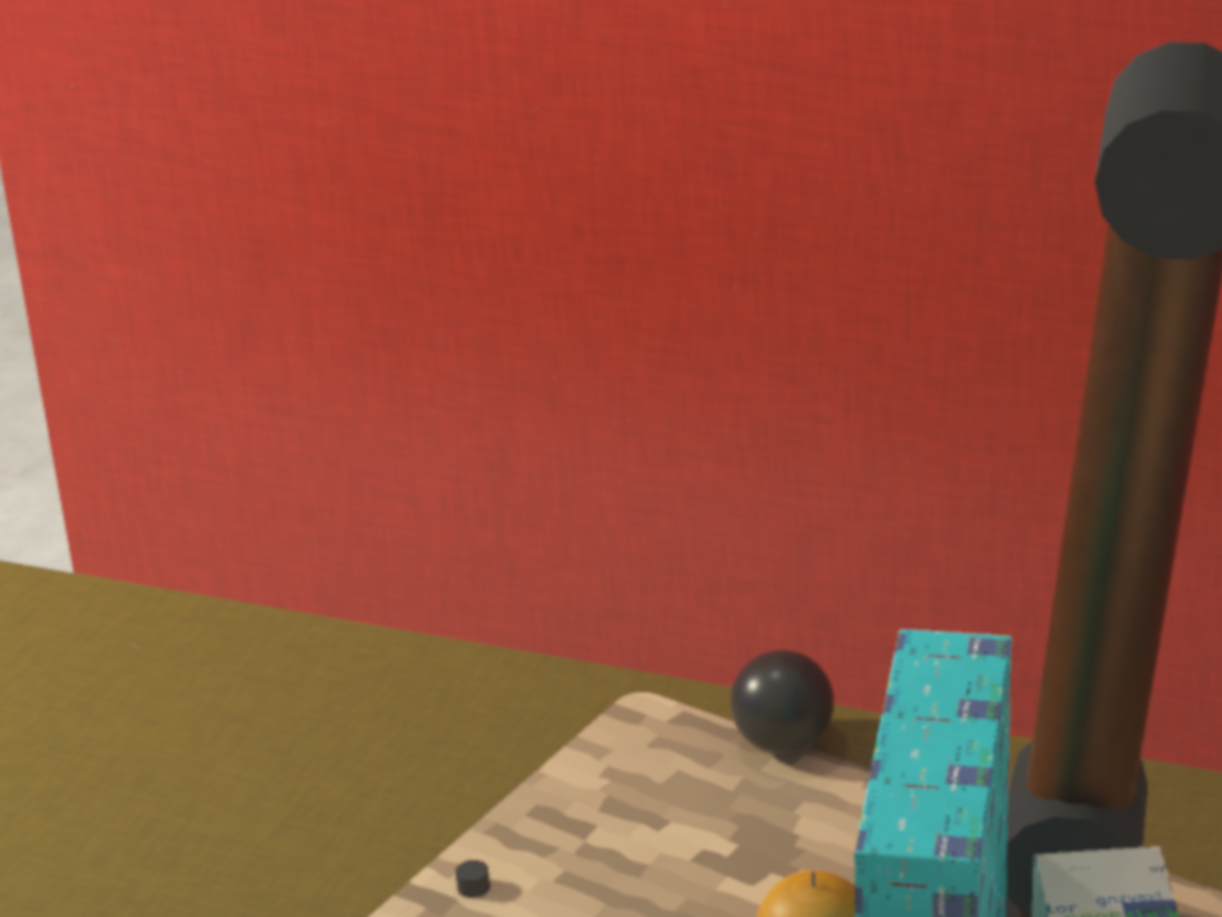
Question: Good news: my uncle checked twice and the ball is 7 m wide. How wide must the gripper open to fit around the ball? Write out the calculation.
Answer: 7 m can't be right, so I'll go by the picture.
Depth ≈ 178.9 cm
Edge pixels: (730, 702), (834, 702)
Span in the image = 834 - 730 = 104 px
Focal length ≈ 2840 px
Physical span = depth × span in the image / focal length = 178.9 × 104 / 2840 = 6.6 cm
